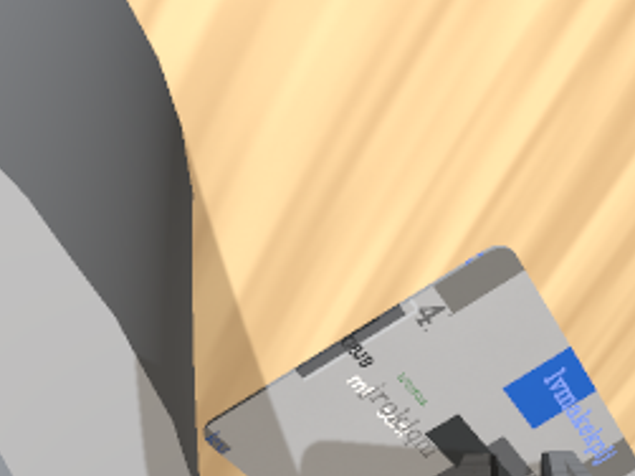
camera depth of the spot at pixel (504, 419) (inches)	5
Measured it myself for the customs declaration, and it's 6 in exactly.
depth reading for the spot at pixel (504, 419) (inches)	6
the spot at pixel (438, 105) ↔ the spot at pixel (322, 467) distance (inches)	3
